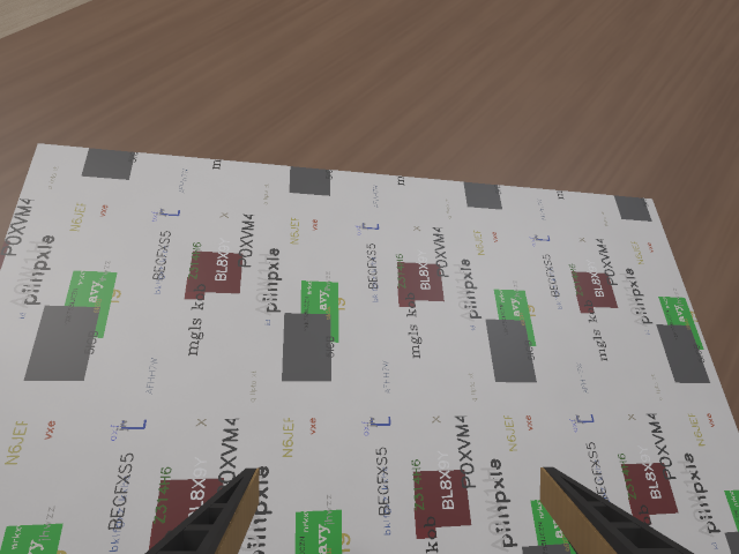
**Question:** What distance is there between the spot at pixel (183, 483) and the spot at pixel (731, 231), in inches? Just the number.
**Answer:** 11.5

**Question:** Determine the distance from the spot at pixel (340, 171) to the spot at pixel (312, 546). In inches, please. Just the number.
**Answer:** 6

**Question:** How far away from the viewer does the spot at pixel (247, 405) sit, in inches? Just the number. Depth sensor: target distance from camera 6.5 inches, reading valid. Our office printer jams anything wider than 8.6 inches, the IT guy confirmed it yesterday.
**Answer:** 6.5

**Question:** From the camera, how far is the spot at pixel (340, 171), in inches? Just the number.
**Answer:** 8.6

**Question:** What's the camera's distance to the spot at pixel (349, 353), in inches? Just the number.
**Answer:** 7.1

